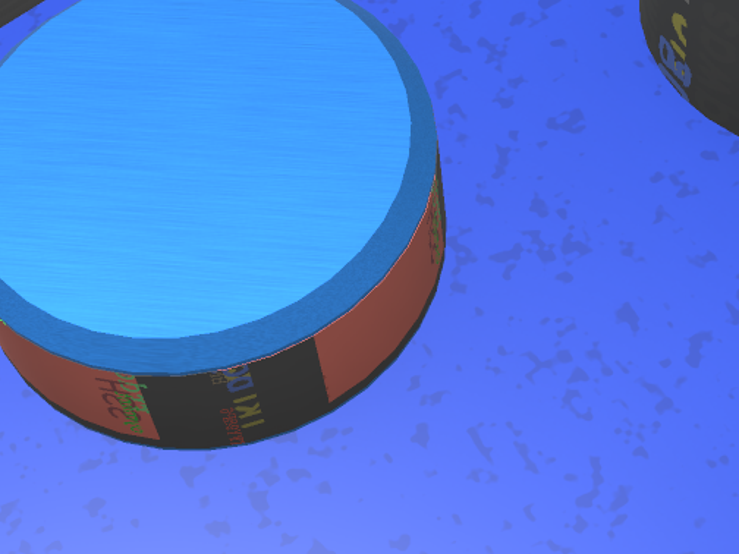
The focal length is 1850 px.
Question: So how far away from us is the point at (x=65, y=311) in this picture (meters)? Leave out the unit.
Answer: 0.294

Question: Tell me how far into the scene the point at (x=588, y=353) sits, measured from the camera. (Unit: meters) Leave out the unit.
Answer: 0.322

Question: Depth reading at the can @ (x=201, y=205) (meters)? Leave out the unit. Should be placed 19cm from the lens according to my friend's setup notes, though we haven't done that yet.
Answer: 0.303

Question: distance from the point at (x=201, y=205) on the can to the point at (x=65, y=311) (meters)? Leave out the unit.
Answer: 0.029

